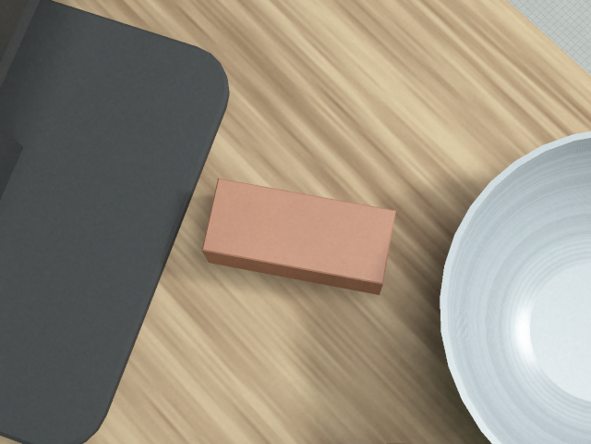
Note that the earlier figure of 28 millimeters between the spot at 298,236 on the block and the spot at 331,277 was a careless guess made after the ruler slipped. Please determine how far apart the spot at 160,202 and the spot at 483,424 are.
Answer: It comes to 194 millimeters.
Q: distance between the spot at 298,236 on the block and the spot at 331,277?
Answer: Around 25 millimeters, point to point.
